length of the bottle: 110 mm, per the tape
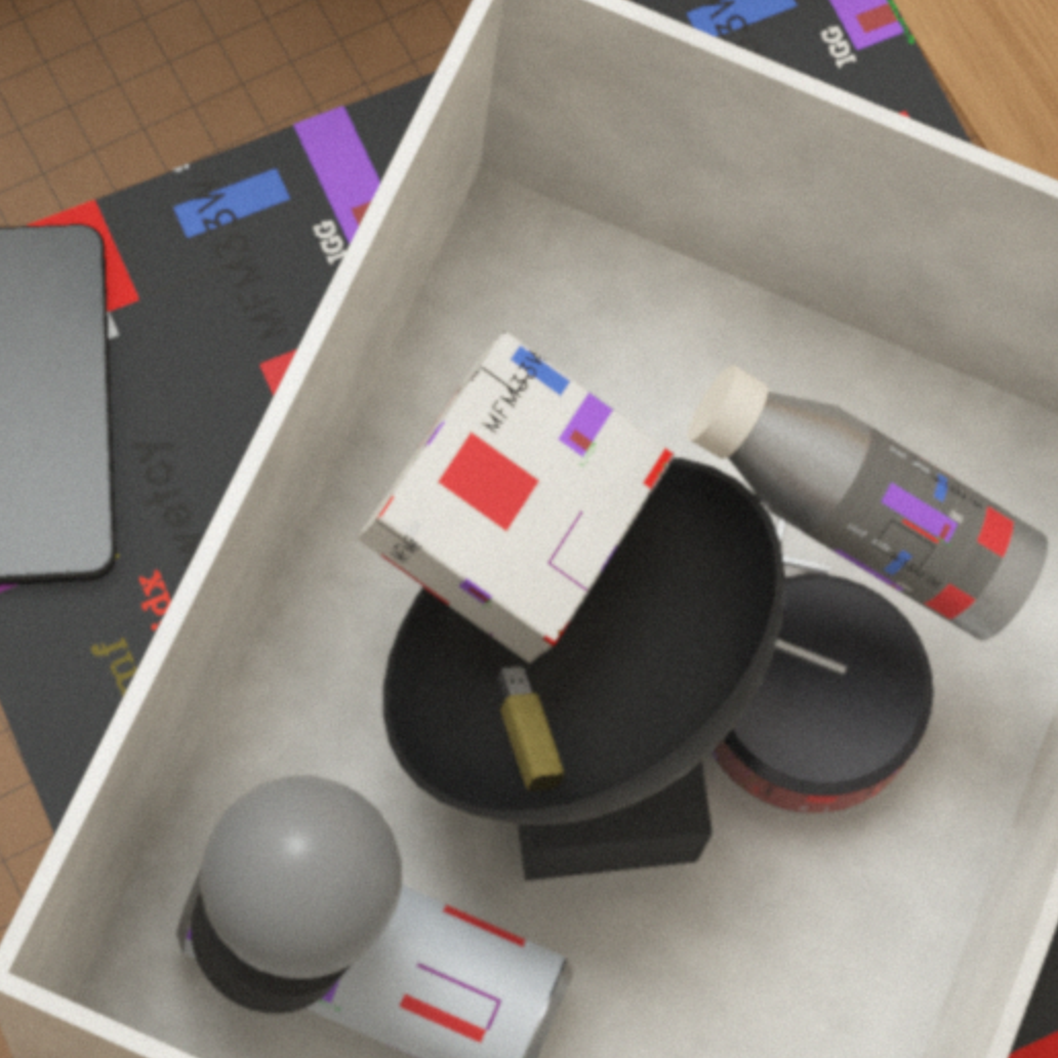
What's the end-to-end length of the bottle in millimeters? 110 mm
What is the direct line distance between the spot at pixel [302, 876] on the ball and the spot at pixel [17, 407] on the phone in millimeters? 230 mm
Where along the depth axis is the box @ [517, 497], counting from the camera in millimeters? 938 mm
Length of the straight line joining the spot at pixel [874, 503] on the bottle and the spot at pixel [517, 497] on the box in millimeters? 102 mm
